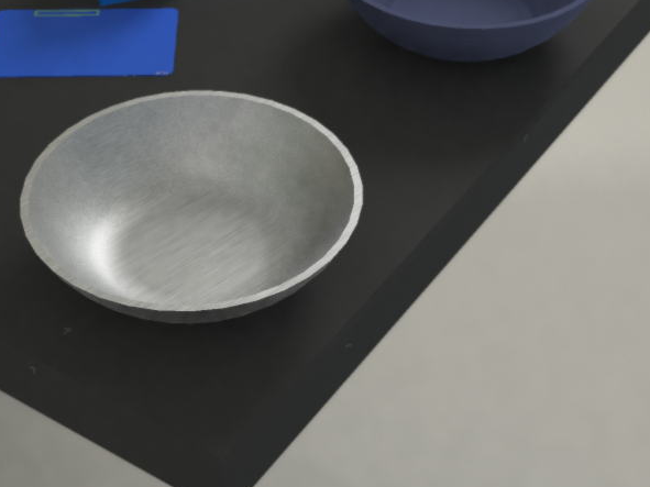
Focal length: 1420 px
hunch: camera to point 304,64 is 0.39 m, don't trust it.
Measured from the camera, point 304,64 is 0.64 m away.
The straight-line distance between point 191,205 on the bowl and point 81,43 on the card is 0.131 m.
